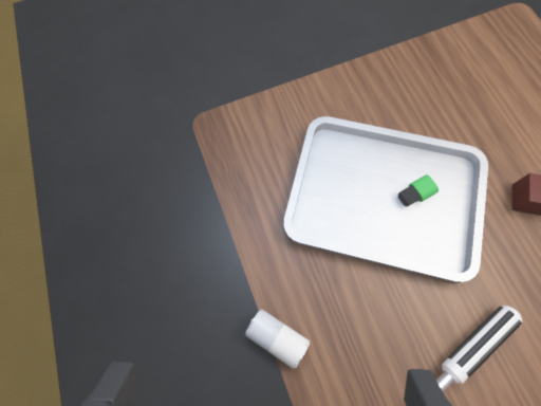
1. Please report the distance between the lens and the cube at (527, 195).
~337 mm
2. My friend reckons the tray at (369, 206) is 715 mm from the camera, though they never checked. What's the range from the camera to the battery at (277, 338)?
~305 mm
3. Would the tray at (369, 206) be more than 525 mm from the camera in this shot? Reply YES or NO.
NO
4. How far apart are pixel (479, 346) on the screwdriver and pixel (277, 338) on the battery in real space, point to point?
~165 mm
